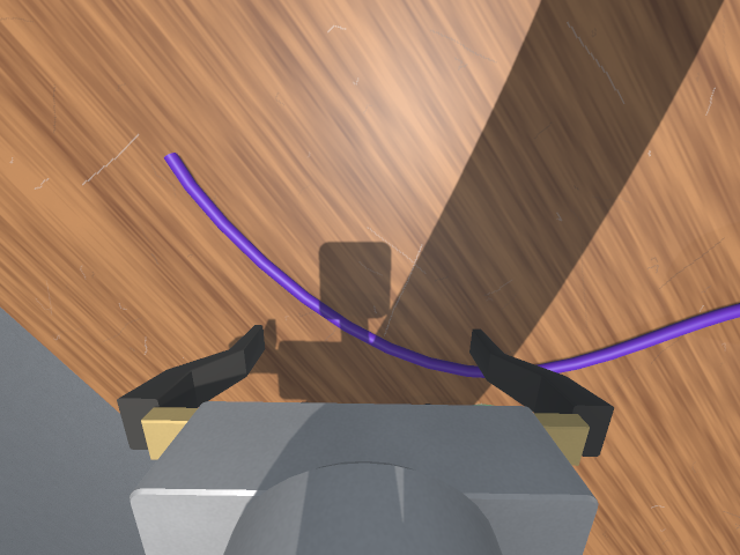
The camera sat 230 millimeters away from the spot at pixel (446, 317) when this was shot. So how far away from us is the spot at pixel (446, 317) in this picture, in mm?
230 millimeters
